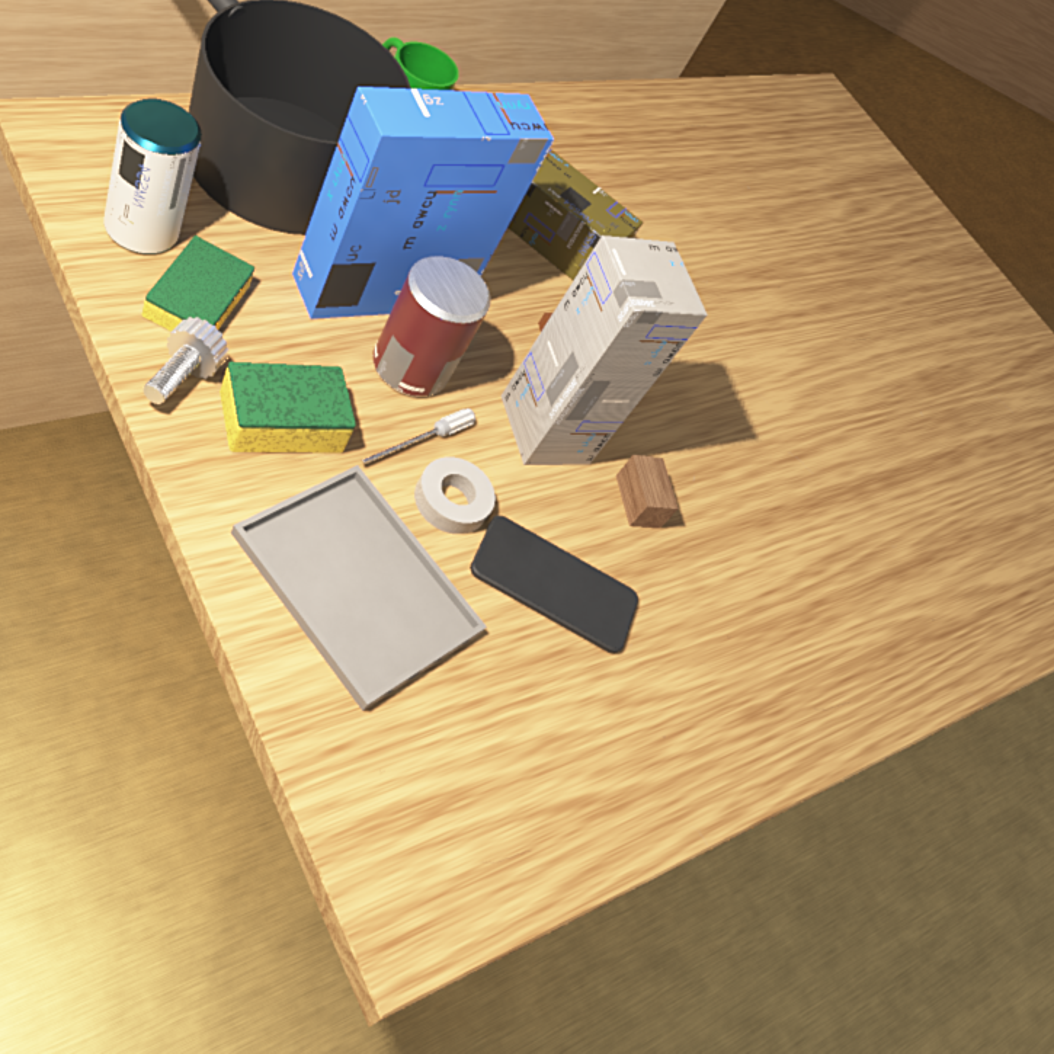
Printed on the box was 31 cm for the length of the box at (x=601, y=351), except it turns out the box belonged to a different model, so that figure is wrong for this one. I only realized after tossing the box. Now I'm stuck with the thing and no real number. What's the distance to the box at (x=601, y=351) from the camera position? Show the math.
Actual size ~ 22.5 cm
Edge pixels: (534, 464), (674, 244)
Size in pixels = sqrt((674 - 534)**2 + (464 - 244)**2) = 261 px
Focal length ~ 1140 px
Distance from the camera = focal length * actual size / size in pixels = 1140 * 22.5 / 261 = 98.3 cm
